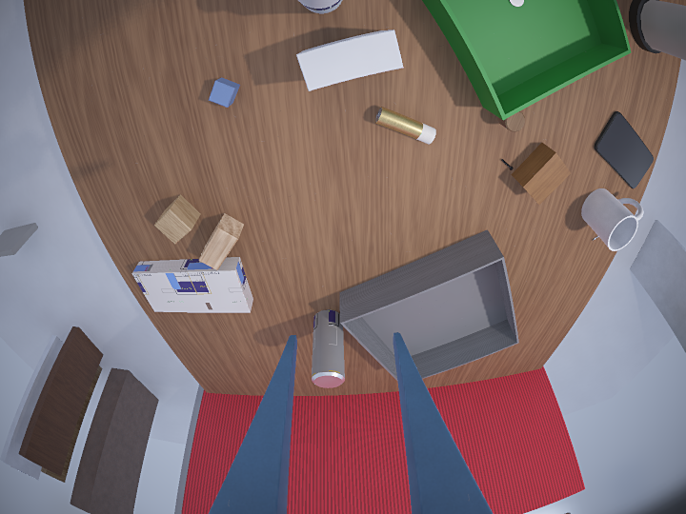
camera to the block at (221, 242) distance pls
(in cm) 41.1
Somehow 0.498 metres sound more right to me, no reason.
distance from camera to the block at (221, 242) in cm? 41.1
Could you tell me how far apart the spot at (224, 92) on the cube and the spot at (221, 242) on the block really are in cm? 19.9
